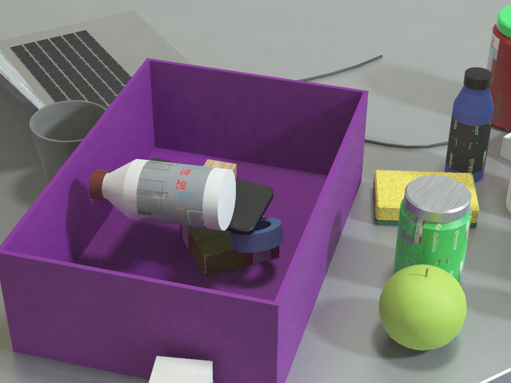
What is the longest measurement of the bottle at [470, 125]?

0.12 m

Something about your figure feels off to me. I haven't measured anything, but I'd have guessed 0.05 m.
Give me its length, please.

0.12 m

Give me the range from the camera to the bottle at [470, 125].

1.23 m

